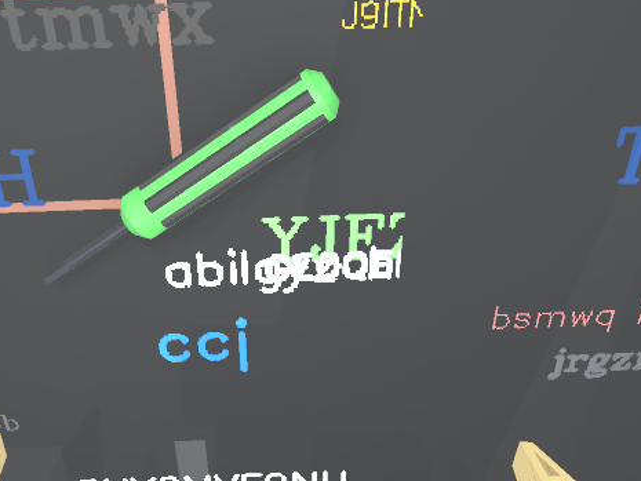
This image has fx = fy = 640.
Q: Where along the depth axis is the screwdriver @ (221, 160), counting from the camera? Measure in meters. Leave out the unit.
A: 0.173
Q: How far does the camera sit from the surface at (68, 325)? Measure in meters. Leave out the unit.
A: 0.211
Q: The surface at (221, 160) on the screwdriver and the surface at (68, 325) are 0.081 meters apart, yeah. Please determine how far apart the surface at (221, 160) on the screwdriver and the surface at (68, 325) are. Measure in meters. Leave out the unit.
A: 0.081
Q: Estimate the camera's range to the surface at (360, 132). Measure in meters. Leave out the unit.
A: 0.178
